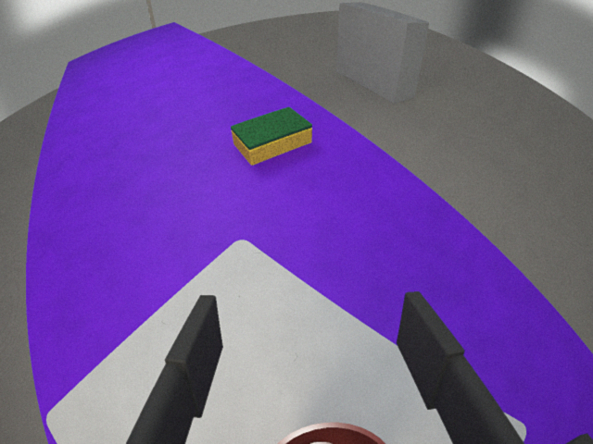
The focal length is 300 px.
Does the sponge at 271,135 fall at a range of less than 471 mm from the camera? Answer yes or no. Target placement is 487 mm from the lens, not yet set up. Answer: Yes.
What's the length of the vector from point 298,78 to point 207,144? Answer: Approximately 2187 mm.
